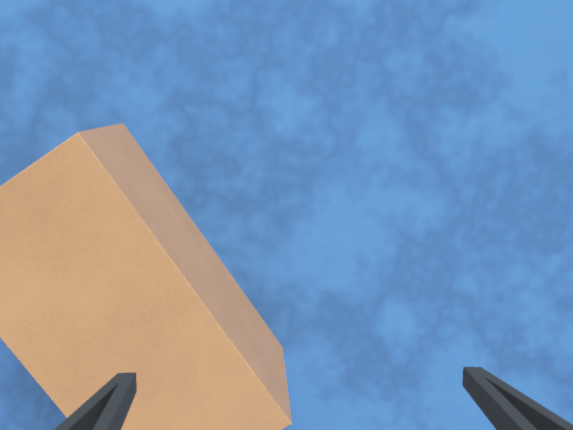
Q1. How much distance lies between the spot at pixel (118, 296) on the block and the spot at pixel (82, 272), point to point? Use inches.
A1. 0.5

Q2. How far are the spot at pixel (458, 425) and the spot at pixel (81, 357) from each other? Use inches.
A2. 6.1

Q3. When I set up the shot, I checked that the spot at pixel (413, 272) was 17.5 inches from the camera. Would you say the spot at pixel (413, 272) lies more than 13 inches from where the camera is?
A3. yes

